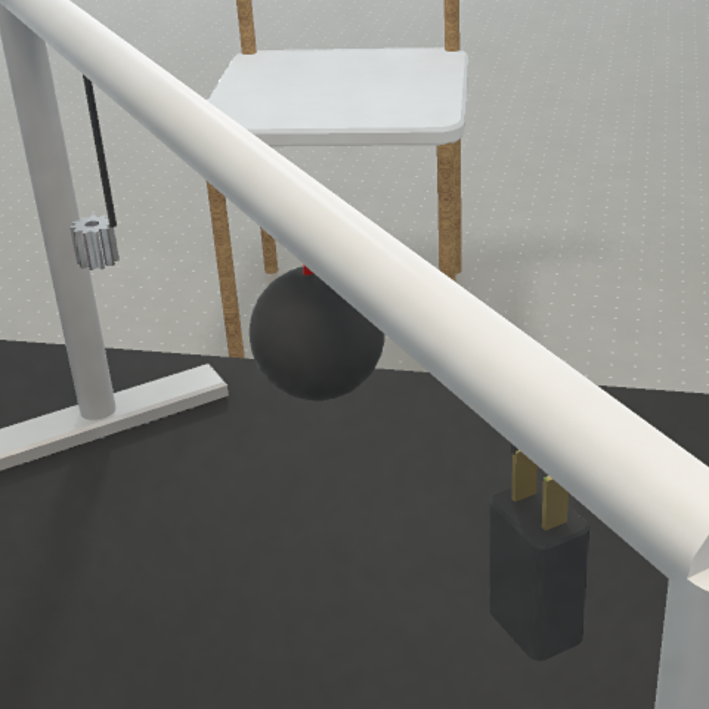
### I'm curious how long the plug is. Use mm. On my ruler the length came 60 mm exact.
60 mm.

